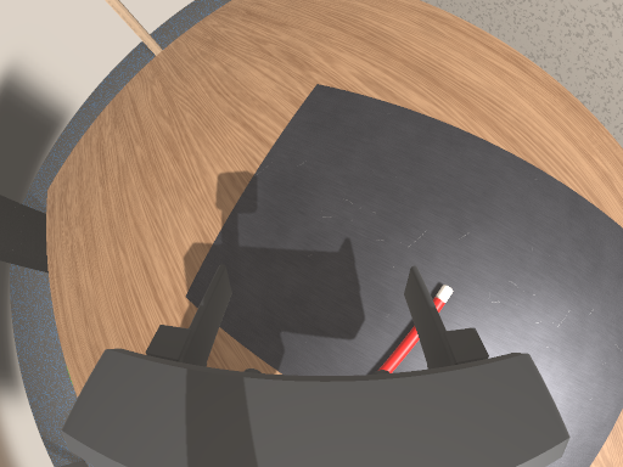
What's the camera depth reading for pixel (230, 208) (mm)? 251 mm.
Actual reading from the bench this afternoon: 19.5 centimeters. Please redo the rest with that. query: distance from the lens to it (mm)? 195 mm.
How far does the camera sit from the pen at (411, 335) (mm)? 133 mm.
